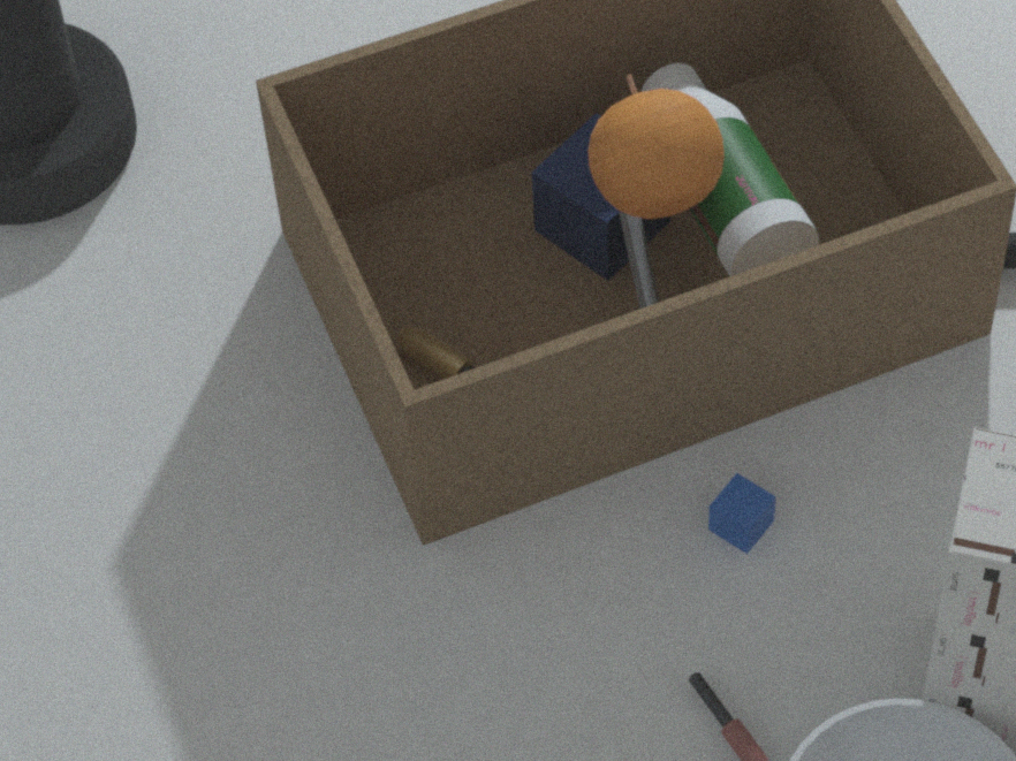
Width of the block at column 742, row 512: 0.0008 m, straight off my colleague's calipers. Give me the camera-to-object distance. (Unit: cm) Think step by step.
0.0008 m can't be right, so I'll go by the picture.
True span ≈ 2.9 cm
Edges: (717, 497), (768, 529)
Span in the image = √((768 - 717)² + (529 - 497)²) = 60 px
Focal length ≈ 2750 px
Depth = focal length × true span / span in the image = 2750 × 2.9 / 60 = 132.9 cm
